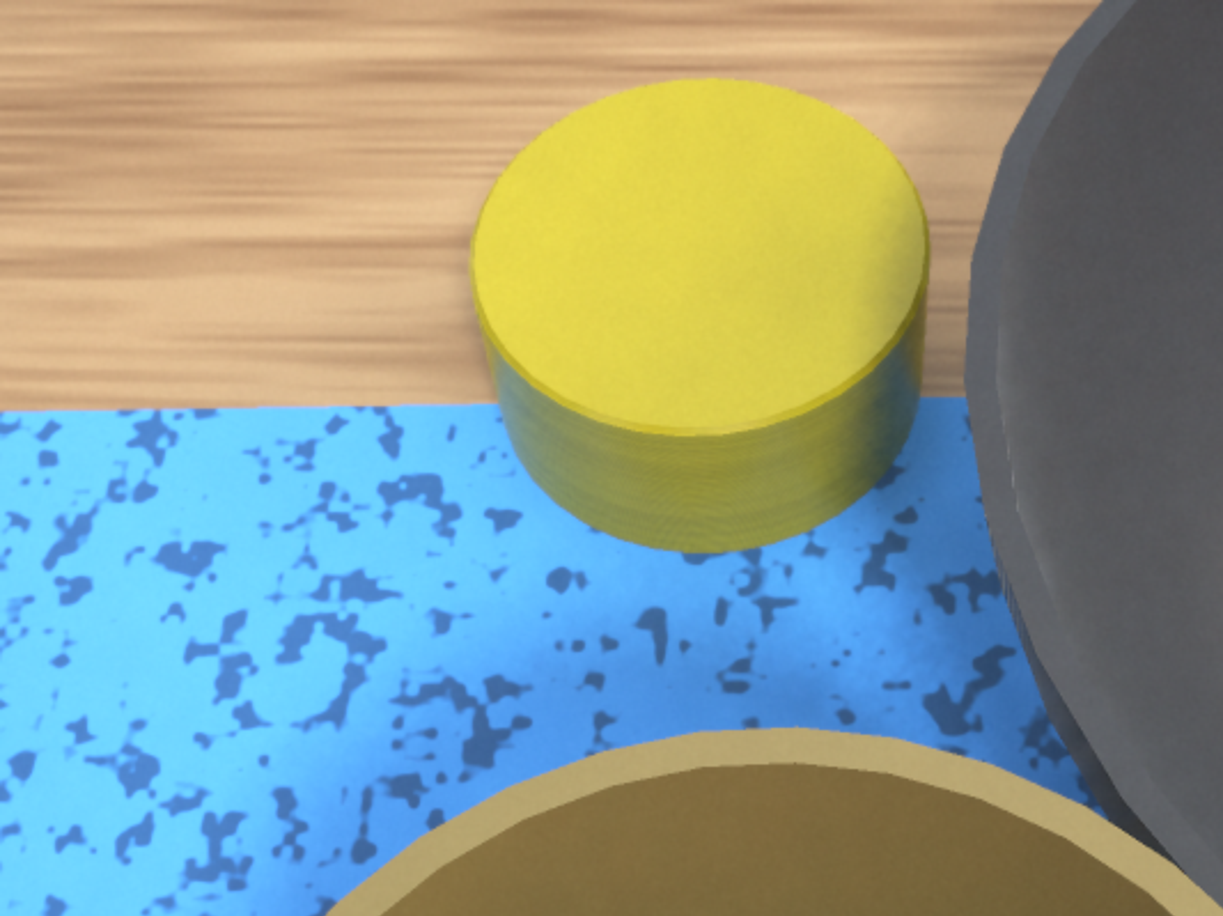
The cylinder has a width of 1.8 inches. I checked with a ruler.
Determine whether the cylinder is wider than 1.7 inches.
yep
